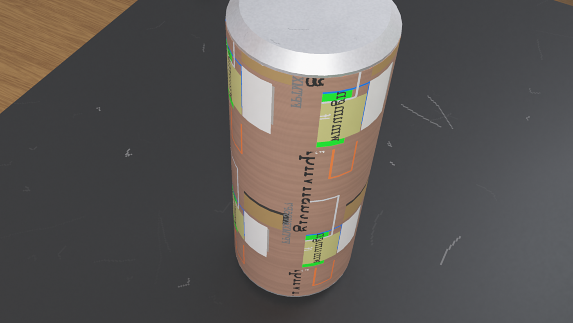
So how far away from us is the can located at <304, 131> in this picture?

The camera is 186mm from the can located at <304, 131>.

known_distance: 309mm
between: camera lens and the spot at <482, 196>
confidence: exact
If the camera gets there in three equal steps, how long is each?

That comes to 103mm.

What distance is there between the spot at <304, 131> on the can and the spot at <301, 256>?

I get 71mm.

